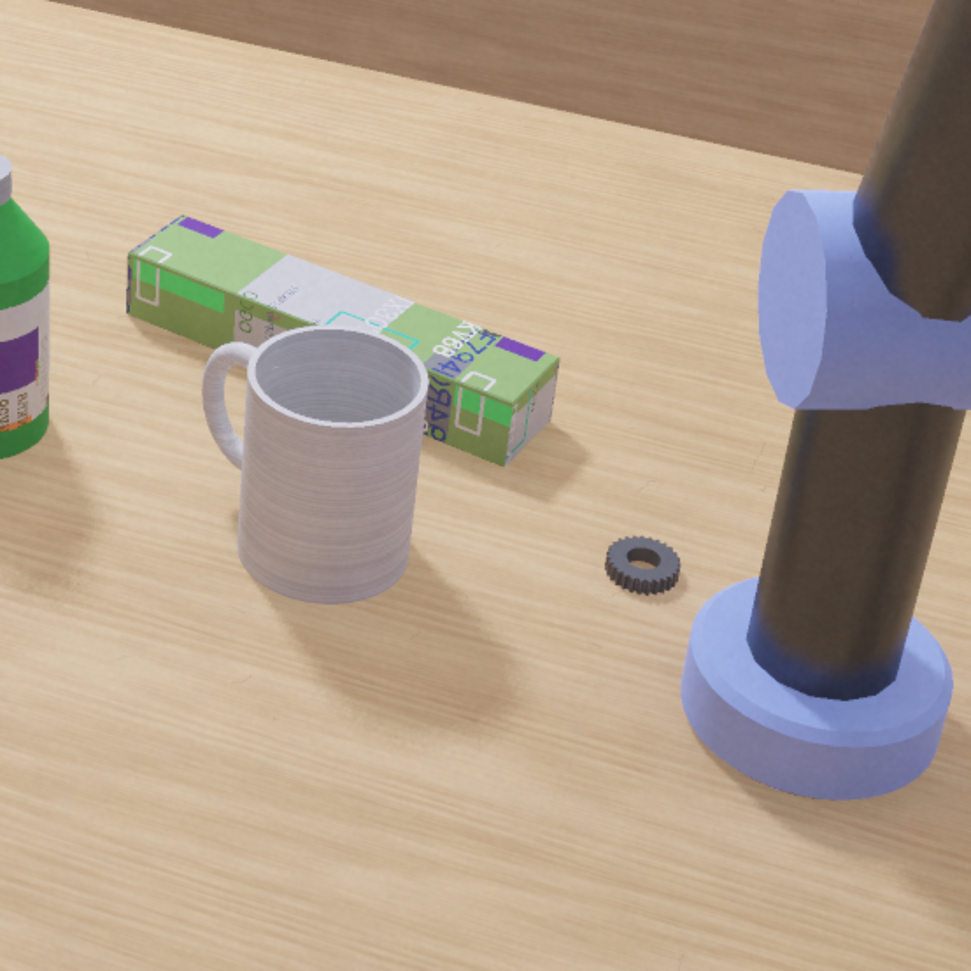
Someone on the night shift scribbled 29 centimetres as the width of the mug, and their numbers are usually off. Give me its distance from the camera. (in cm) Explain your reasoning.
True size ≈ 7.8 cm
Edges: (233, 465), (418, 465)
Size in pixels = 418 - 233 = 185 px
Focal length ≈ 2320 px
Distance from the camera = focal length * true size / size in pixels = 2320 * 7.8 / 185 = 97.8 cm
